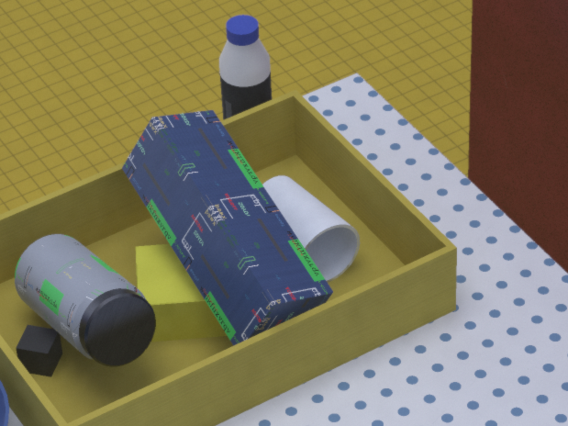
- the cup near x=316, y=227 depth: 1.93 m
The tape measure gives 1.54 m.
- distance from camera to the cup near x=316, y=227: 1.54 m
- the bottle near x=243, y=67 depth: 1.63 m
